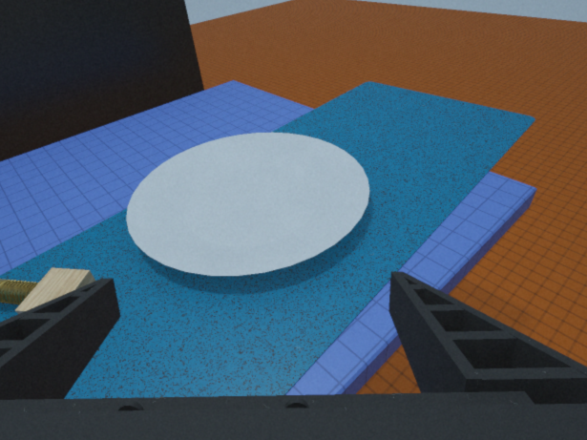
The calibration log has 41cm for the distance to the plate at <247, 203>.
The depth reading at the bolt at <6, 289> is 30.7cm.
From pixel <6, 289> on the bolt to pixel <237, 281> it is 19.2cm.
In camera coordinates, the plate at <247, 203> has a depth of 41cm.
